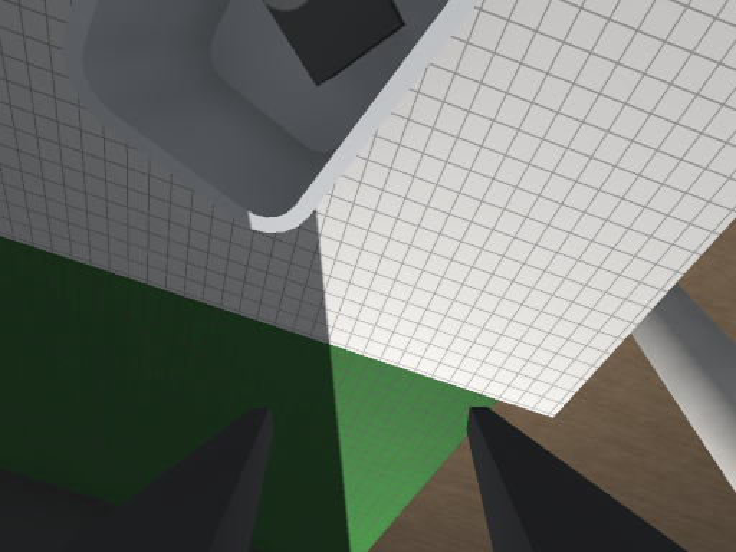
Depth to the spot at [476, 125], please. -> approx. 19.2 cm
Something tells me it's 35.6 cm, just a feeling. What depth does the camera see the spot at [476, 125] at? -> approx. 19.2 cm
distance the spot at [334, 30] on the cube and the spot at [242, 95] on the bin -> approx. 7 cm
